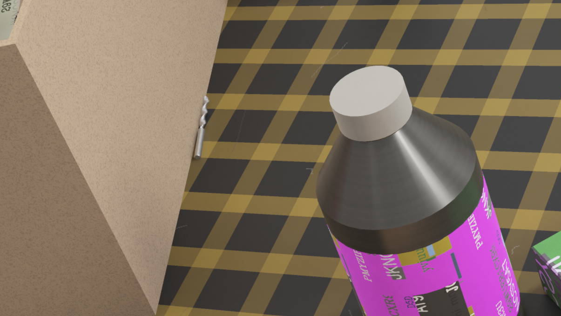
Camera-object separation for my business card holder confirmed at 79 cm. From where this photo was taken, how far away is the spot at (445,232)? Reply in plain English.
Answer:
The distance from the camera to the spot at (445,232) is 64.5 cm.
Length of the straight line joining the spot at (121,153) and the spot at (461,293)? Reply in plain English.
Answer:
A straight line from the spot at (121,153) to the spot at (461,293) would be 19.7 cm long.
